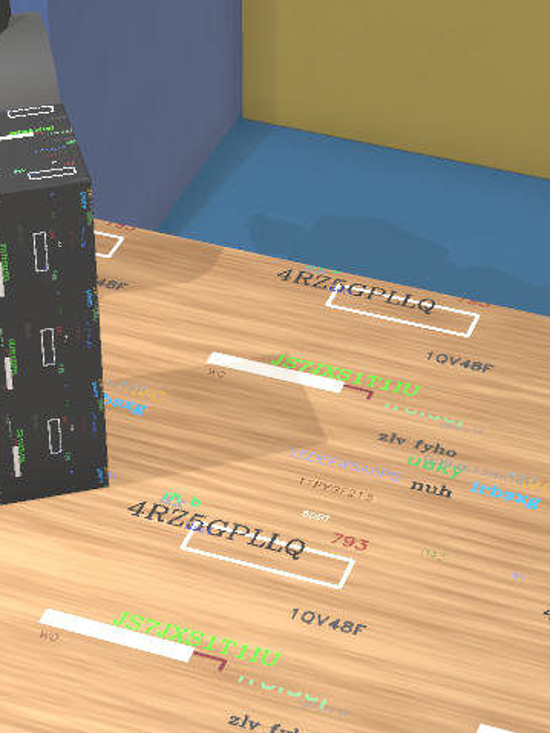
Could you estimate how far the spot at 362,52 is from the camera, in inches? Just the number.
94.3
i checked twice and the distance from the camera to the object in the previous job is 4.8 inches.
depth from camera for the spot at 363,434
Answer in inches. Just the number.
43.1
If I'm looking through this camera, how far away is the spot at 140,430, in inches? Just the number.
43.2
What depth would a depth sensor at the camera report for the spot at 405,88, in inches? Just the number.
94.6
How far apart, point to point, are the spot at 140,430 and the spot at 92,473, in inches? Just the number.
1.9
